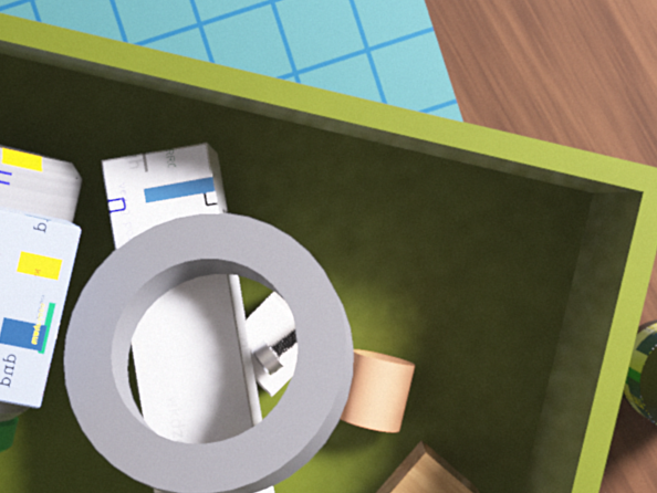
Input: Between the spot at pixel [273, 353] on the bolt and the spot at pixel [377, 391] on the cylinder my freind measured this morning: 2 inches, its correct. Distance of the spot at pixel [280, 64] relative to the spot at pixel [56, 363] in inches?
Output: 7
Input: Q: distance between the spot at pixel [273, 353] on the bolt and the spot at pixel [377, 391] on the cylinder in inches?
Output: 2
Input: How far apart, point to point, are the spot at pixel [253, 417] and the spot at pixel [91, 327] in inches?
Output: 3
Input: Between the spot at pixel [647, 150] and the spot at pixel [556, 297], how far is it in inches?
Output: 3
